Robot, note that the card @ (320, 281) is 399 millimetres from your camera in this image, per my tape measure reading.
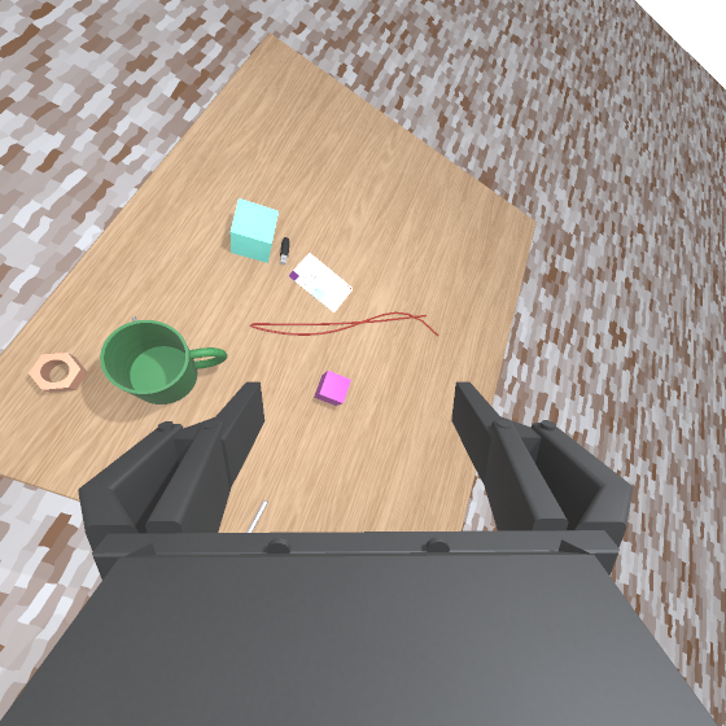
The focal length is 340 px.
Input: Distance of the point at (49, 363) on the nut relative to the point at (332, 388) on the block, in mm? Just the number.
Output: 240
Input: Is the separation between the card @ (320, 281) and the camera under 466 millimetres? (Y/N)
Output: Y.
